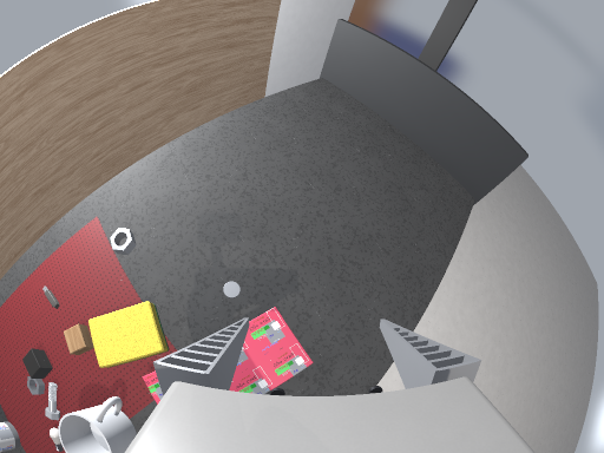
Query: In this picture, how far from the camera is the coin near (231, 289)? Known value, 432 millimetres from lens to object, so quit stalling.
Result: That's given as 432 millimetres.
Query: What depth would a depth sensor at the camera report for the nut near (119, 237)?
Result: Depth: 414 millimetres.
